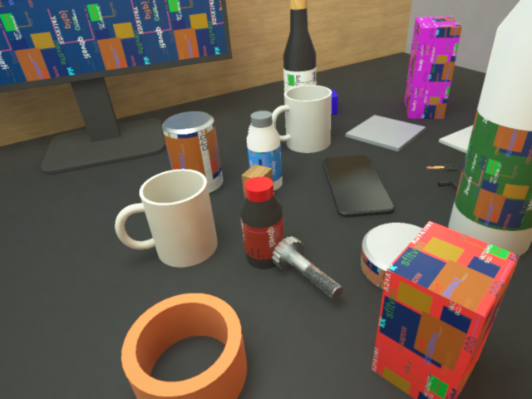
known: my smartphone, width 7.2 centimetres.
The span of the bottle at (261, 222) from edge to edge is 4.4 centimetres.
